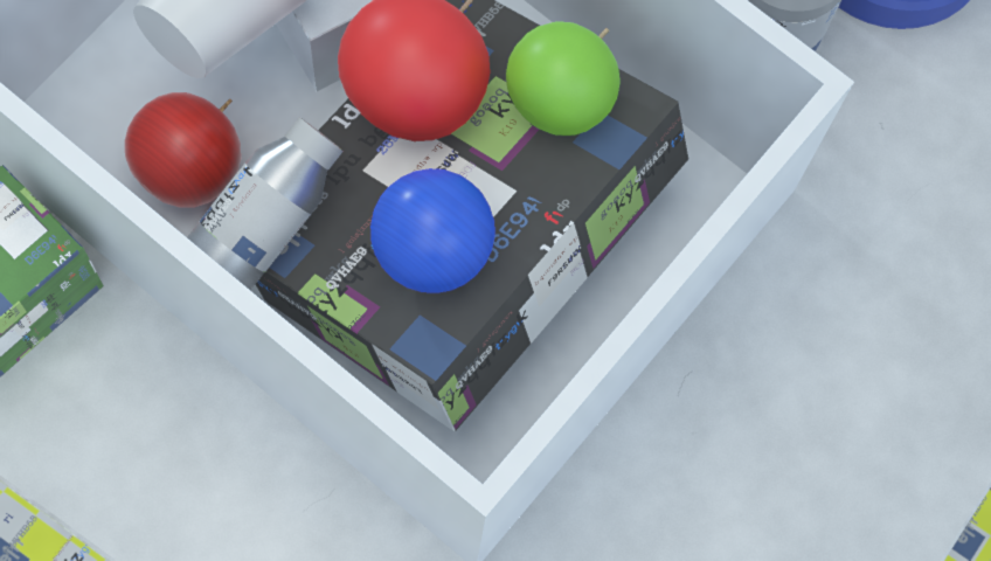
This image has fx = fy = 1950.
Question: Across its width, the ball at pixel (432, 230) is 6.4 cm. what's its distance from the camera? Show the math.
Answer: Real span = 6.4 cm (given)
Opposite edges: (371, 230), (493, 230)
Span in the image = 493 − 371 = 122 px
Distance = focal length × real span ÷ span in the image = 1950 × 6.4 ÷ 122 = 102.3 cm
